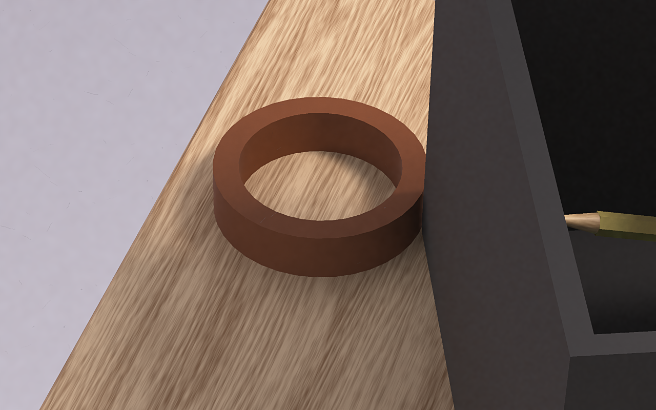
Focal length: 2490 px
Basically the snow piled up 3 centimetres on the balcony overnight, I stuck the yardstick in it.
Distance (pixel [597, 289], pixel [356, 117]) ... 14 centimetres.
